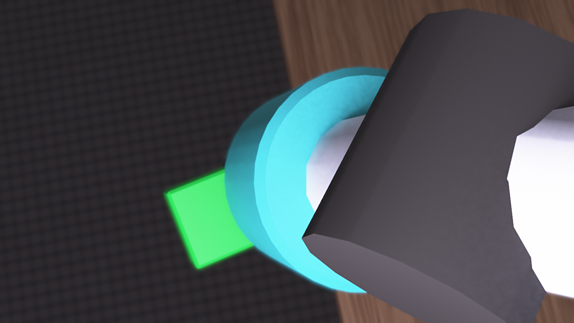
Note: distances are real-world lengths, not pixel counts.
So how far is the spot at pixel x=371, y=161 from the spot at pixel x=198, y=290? 47.6 in
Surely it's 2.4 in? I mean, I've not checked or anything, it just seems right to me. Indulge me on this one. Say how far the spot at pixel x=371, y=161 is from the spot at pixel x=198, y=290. 47.6 in
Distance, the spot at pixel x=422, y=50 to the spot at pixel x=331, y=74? 3.1 in
